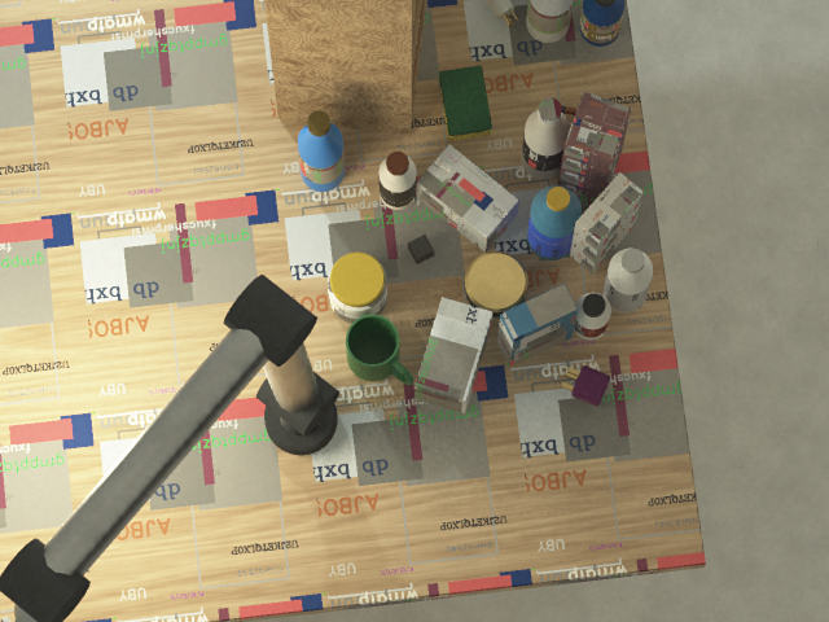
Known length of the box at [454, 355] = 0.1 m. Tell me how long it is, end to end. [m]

It's 0.1 m long.

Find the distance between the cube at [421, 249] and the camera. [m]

The depth is 3.41 m.

